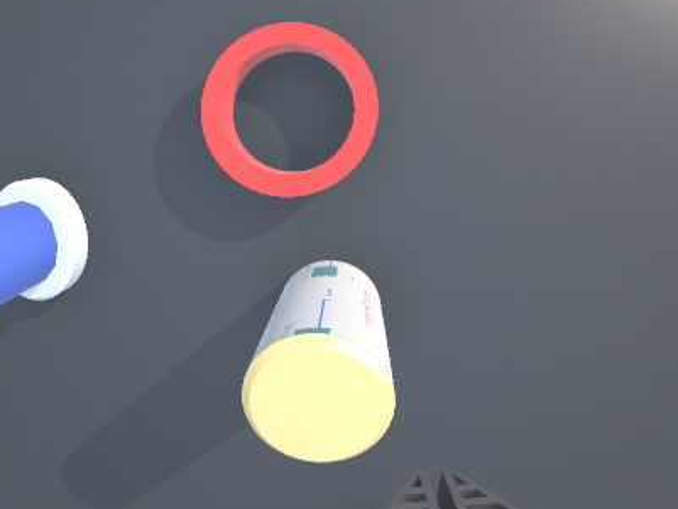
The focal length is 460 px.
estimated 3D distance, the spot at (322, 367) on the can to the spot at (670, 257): 28.4 centimetres
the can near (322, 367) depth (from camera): 17.7 centimetres
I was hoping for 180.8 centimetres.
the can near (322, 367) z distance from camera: 17.7 centimetres
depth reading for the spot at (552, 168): 27.3 centimetres
